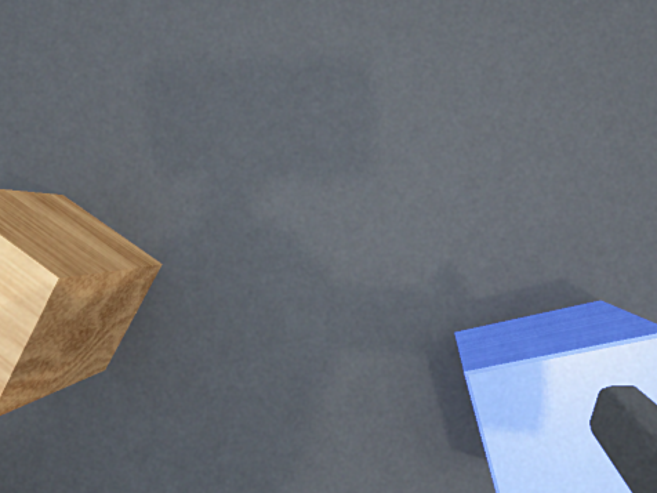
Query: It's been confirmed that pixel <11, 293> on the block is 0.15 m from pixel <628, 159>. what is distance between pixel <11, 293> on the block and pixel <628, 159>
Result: 0.15 m
